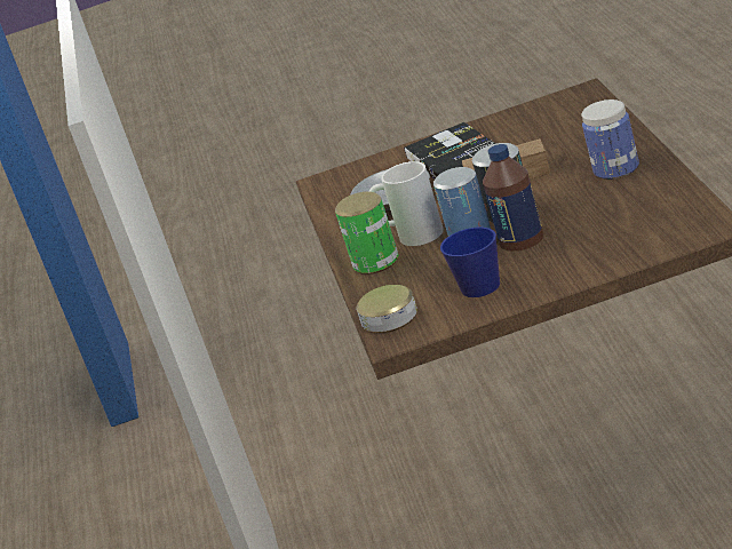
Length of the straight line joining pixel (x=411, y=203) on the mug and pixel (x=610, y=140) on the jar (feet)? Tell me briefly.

Somewhere around 1.1 feet.

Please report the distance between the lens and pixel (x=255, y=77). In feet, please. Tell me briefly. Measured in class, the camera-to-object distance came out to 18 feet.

The depth is 18 feet.

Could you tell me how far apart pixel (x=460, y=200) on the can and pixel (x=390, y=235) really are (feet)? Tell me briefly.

Straight line: 0.4 feet.

